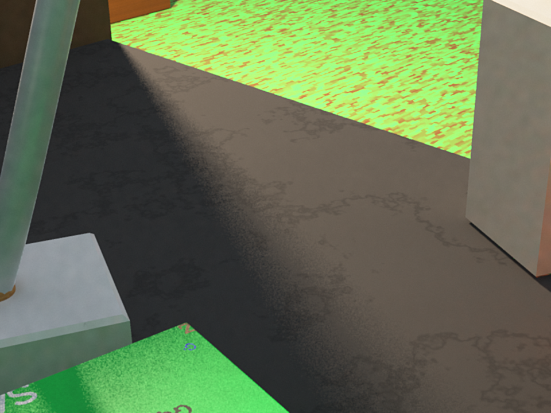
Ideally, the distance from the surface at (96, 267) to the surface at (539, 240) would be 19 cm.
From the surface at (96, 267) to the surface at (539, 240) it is 18 cm.
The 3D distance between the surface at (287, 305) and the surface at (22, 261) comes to 11 cm.
